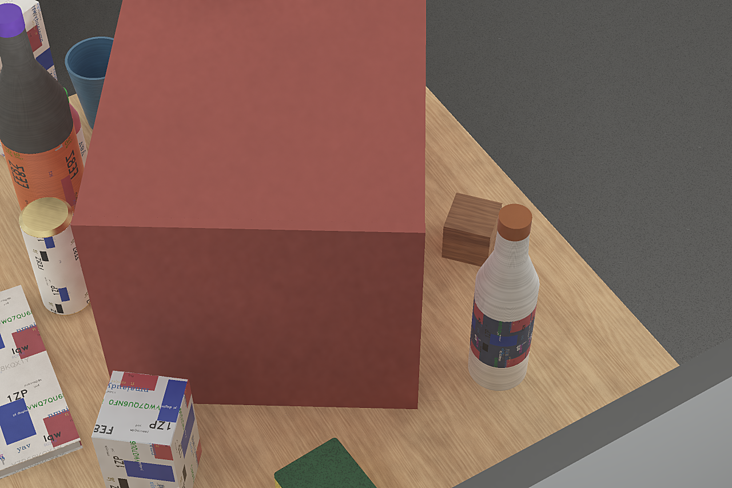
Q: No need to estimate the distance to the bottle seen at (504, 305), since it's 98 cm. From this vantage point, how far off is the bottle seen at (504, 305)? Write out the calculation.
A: Distance from the camera = 98.0 cm (from the question)
There's nothing to calculate: the depth is 98.0 cm.
